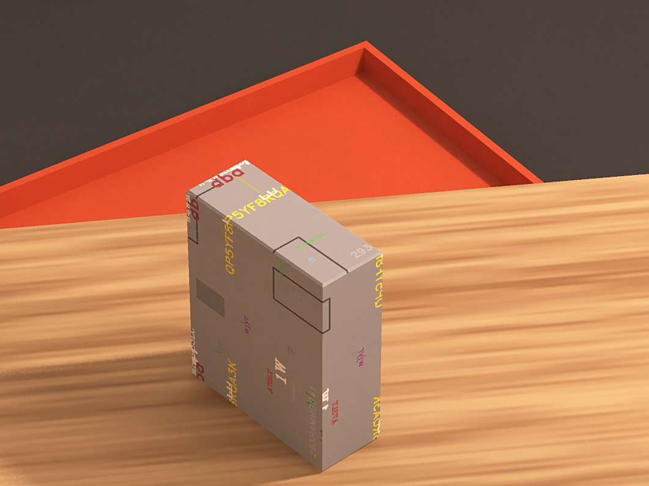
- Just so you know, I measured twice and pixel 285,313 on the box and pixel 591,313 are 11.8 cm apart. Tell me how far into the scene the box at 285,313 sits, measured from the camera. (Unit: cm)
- 79cm.
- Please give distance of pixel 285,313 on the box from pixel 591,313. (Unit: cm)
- 11.8cm.
